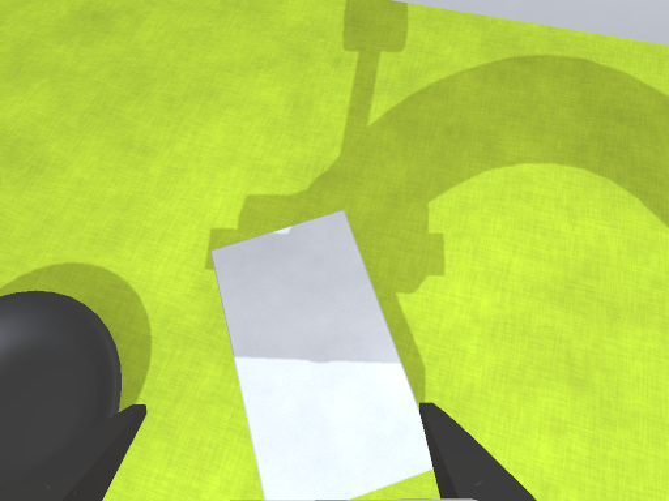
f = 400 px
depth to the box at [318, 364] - 196 millimeters
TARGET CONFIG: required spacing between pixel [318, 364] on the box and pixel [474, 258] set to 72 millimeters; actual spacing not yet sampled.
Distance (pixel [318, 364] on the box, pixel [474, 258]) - 131 millimeters
